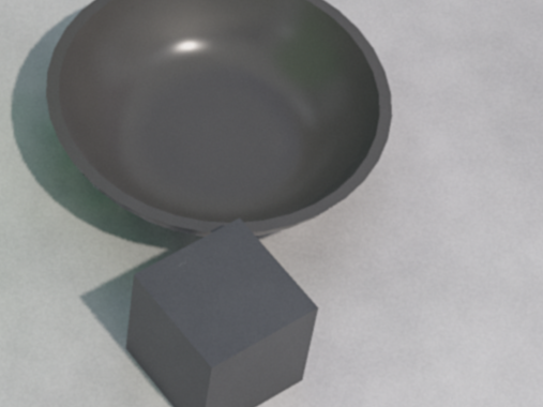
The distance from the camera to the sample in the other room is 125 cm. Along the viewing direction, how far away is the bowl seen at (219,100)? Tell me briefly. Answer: Its depth is about 59.2 cm.
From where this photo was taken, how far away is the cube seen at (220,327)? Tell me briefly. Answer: Estimated at 52 cm.
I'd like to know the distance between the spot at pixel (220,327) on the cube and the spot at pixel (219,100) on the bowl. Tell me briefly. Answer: About 8.9 cm apart.
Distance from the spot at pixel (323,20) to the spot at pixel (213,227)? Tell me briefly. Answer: It comes to 7.2 cm.
